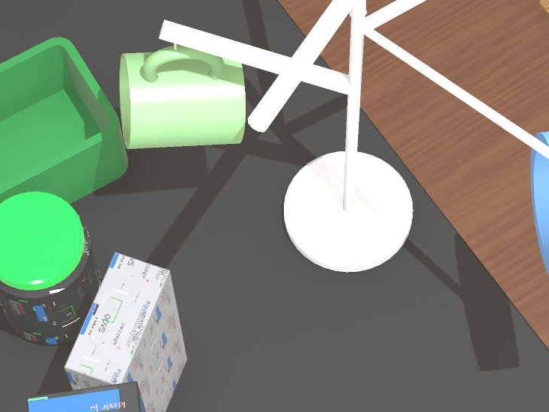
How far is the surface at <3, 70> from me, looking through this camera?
The range from the camera to the surface at <3, 70> is 51.9 inches.
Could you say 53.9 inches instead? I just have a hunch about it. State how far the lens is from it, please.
The surface at <3, 70> sits 51.9 inches from the camera.
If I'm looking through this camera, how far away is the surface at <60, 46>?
The surface at <60, 46> has a depth from the camera of 52.3 inches.
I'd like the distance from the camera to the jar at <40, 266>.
Relative to the camera, the jar at <40, 266> sits at a depth of 47 inches.
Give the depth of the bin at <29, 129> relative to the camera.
Measured from the camera, the bin at <29, 129> is 54.1 inches away.
